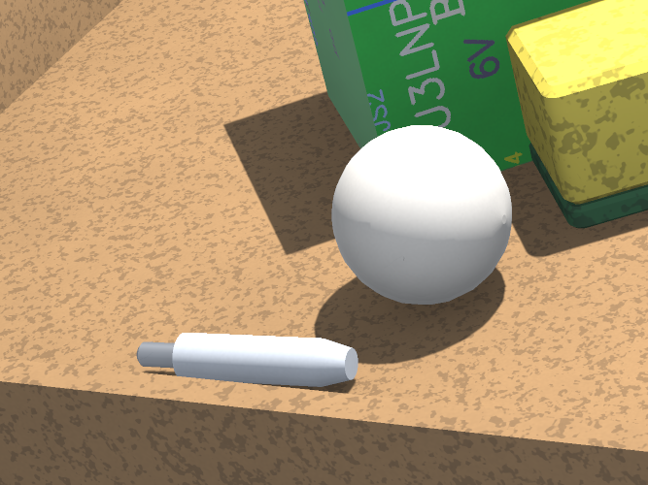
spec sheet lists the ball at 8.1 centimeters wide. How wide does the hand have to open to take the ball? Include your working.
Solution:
Real size: about 8.1 cm (from the question)
So the width is 8.1 cm.
